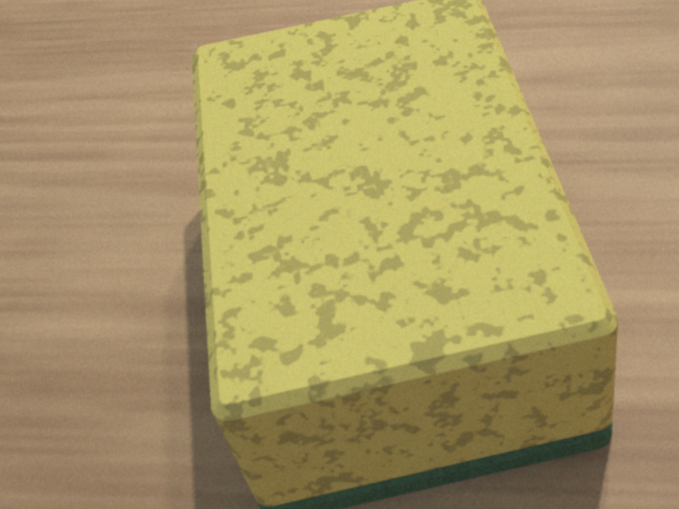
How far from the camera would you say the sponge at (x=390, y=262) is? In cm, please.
18.4cm
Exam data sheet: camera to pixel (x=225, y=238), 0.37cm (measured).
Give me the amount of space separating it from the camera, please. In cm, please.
It looks closer to 19.6cm, so I'd double-check that 0.37cm.
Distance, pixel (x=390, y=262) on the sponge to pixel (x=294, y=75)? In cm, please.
6.5cm
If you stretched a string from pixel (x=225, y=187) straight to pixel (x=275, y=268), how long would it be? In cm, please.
2.7cm
